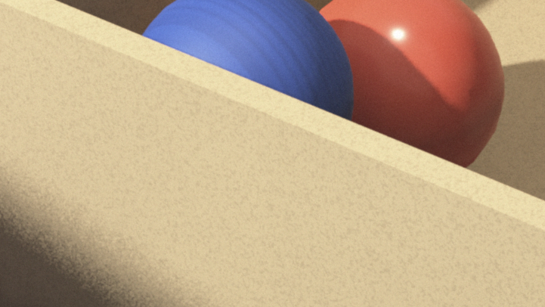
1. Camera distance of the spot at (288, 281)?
~52 cm
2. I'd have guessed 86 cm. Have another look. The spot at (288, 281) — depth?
~52 cm
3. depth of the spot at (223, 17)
~58 cm
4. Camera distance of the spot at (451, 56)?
~62 cm
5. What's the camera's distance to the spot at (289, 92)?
~57 cm
